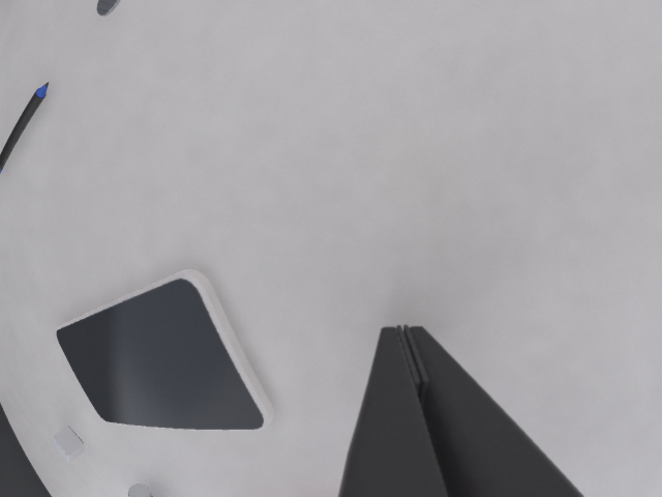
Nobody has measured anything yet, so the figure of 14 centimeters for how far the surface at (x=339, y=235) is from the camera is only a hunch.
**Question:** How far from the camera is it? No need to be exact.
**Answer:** 10 centimeters

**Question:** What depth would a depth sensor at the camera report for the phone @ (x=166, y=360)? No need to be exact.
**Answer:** 13 centimeters

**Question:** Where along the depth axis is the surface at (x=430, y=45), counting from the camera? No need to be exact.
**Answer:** 8 centimeters

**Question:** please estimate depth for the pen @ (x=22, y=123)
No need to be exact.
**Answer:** 13 centimeters

